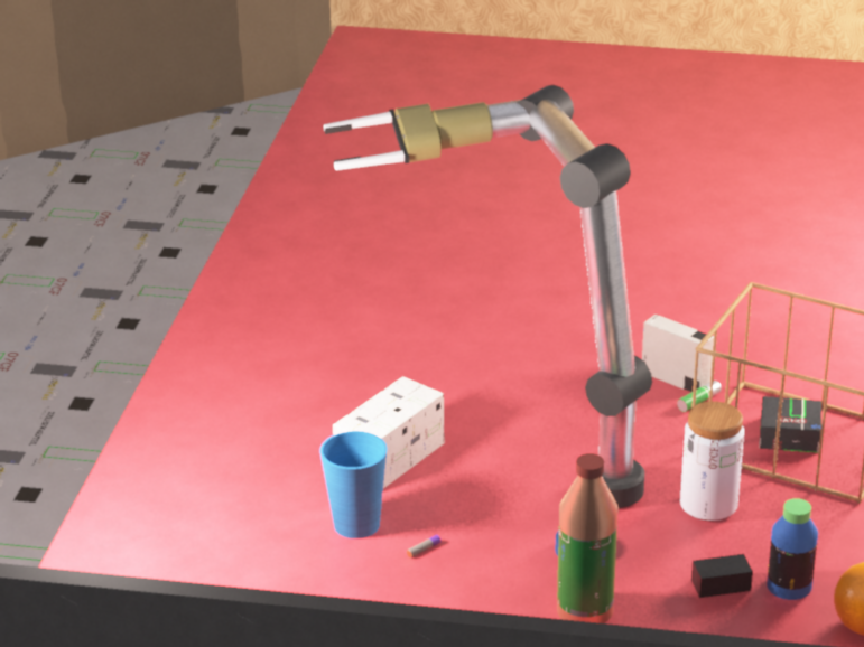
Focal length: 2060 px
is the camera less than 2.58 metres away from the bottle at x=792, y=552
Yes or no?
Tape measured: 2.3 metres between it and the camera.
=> Yes
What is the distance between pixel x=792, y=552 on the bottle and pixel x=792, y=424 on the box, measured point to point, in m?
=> 0.31 metres
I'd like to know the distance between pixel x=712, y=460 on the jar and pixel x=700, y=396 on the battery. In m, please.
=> 0.27 metres
